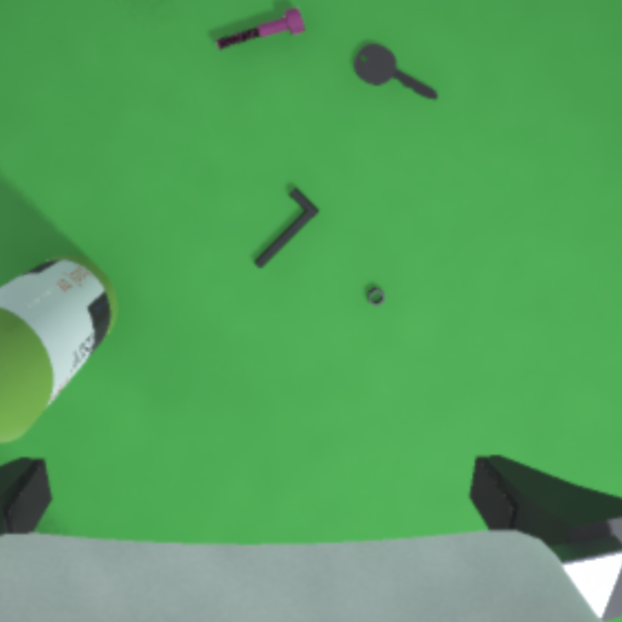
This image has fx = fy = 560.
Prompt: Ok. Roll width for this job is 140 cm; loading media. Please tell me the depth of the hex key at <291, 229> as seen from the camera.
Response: 32.7 cm

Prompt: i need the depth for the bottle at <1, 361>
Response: 20.8 cm

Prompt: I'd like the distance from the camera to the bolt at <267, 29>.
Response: 28.5 cm

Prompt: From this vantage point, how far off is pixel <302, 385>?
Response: 36.4 cm

